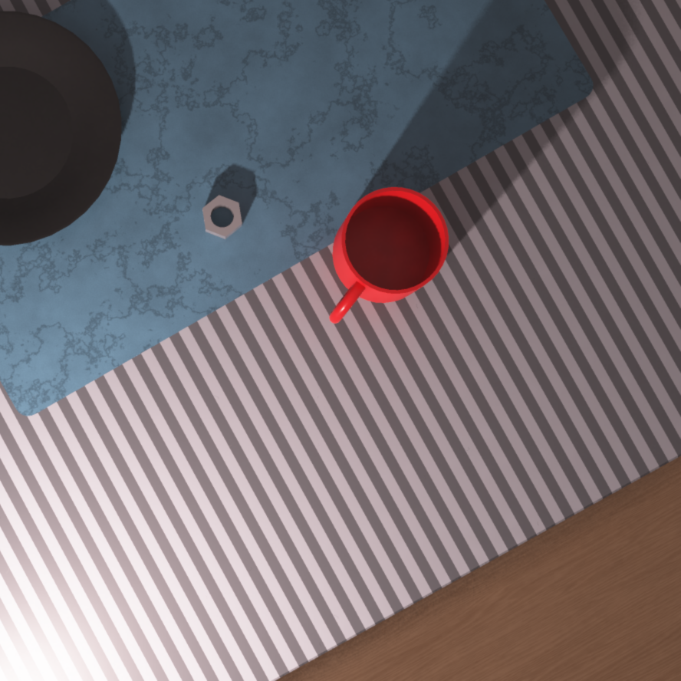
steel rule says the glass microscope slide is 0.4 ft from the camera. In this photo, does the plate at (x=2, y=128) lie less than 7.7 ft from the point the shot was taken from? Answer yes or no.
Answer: Yes
